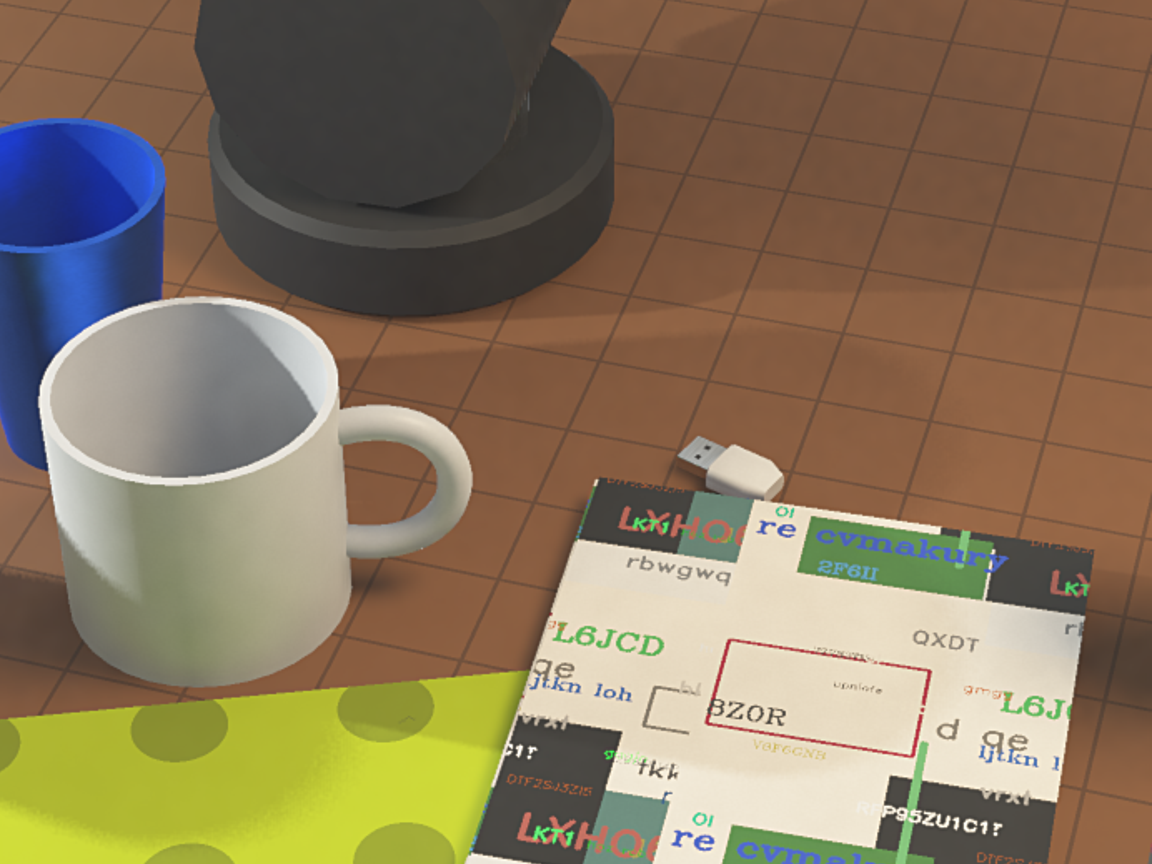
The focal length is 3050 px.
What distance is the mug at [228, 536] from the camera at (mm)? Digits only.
838
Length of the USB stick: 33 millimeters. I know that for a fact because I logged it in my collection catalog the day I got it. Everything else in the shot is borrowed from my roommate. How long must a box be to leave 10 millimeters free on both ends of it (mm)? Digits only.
53
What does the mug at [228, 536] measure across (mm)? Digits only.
116
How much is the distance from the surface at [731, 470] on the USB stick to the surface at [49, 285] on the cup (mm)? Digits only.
213
